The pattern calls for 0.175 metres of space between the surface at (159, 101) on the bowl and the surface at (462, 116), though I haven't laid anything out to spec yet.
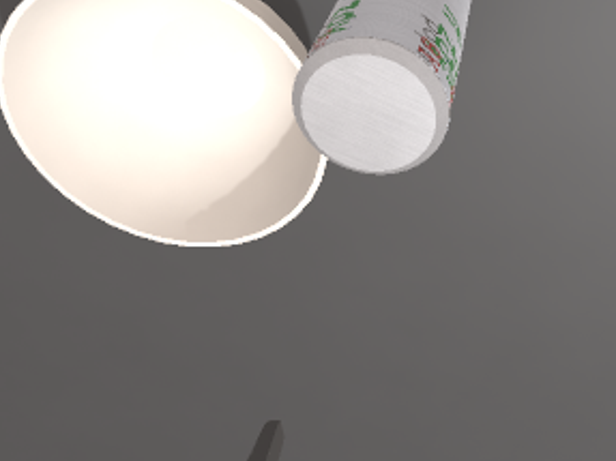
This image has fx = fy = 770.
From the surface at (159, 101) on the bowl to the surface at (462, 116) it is 0.158 metres.
